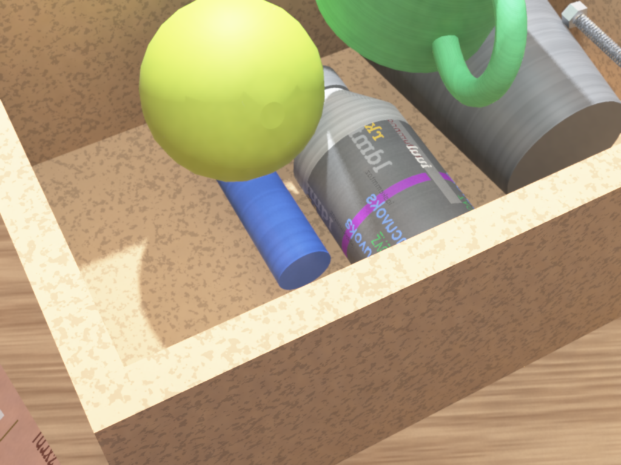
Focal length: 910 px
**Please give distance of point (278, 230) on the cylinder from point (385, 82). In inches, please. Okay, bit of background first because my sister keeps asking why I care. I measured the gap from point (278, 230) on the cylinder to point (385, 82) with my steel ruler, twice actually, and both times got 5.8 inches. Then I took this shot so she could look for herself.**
5.8

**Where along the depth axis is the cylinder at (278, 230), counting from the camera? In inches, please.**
18

